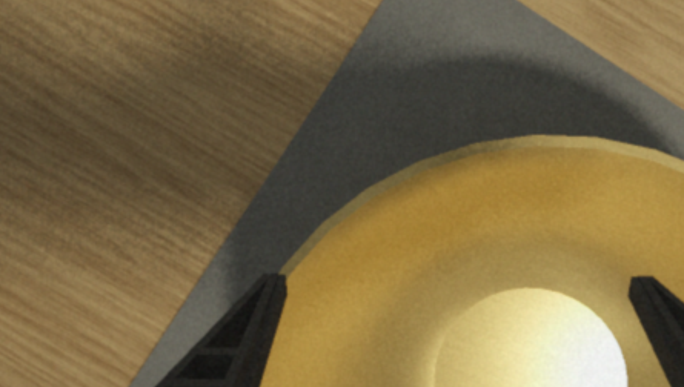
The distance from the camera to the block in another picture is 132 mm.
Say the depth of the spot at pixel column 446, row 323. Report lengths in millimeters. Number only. 261
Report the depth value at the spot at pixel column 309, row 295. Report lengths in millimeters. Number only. 218
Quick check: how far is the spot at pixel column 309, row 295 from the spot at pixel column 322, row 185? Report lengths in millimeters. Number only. 68
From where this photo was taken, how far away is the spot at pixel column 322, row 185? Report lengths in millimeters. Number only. 276
